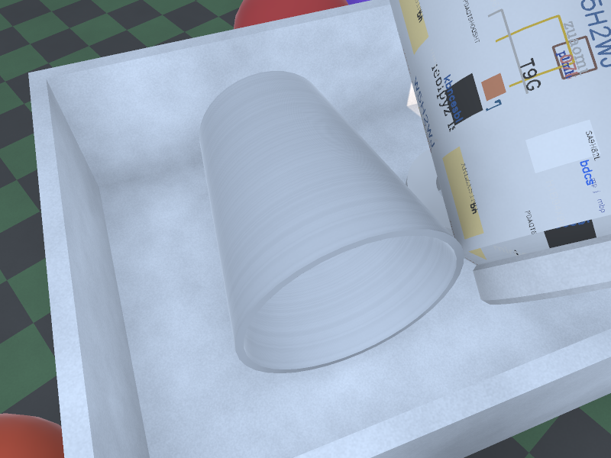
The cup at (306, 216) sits 0.16m from the camera.
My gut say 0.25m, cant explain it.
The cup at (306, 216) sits 0.16m from the camera.
